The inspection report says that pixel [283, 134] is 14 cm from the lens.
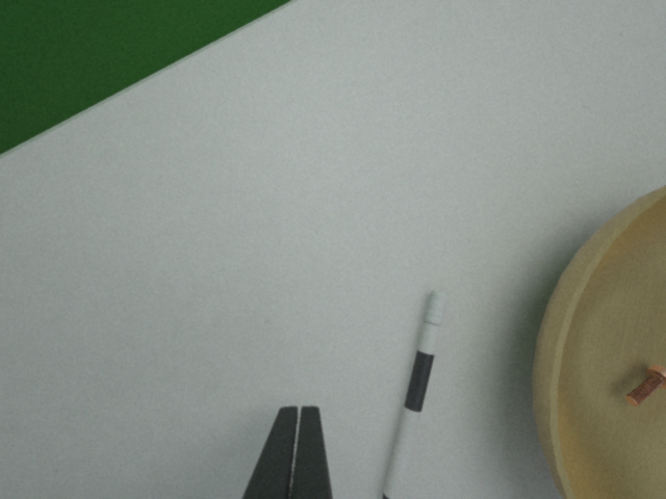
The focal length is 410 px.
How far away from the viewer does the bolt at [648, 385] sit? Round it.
Roughly 17 cm.
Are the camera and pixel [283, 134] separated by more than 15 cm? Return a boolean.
False
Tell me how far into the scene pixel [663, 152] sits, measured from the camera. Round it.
Roughly 18 cm.
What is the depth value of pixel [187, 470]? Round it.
Roughly 14 cm.
